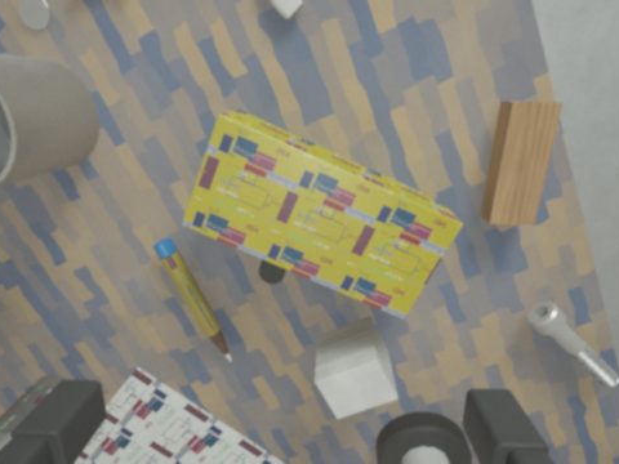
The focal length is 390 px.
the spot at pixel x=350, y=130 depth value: 11.5 inches.
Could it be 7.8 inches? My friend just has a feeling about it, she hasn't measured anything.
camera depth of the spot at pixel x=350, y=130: 11.5 inches.
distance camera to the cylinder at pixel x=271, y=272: 11.4 inches.
